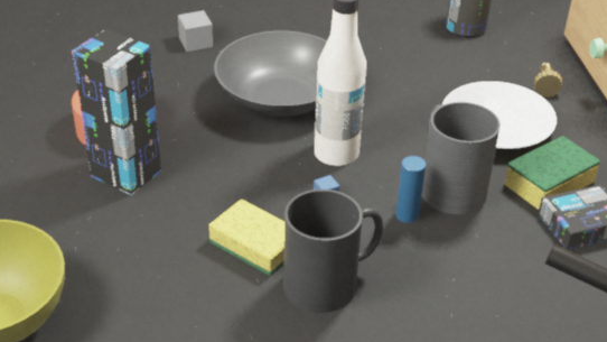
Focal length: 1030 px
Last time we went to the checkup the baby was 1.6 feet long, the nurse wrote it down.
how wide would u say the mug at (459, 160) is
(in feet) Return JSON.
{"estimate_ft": 0.3}
